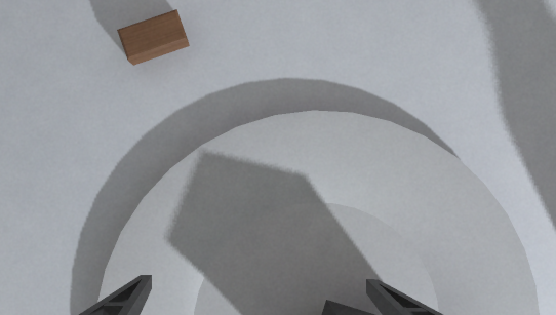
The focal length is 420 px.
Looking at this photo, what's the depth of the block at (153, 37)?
22 centimetres
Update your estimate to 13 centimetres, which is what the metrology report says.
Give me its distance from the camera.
13 centimetres
